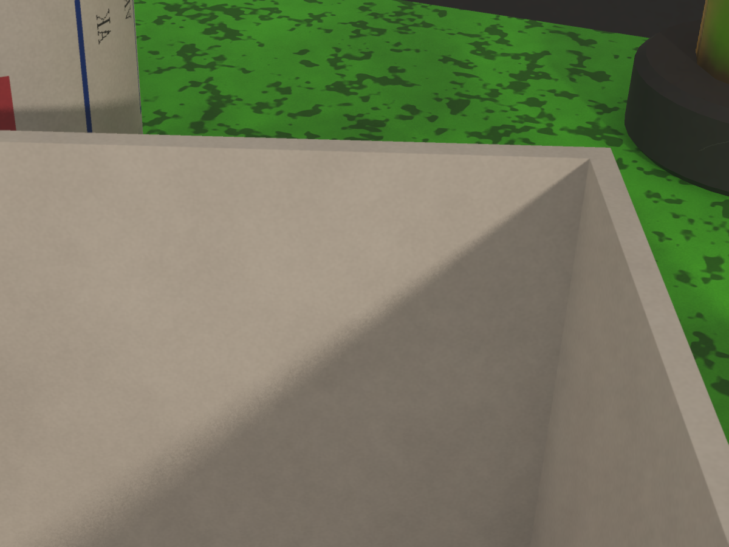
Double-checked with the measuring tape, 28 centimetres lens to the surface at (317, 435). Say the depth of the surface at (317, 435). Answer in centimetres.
28
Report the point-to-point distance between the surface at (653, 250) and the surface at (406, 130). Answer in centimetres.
13.4
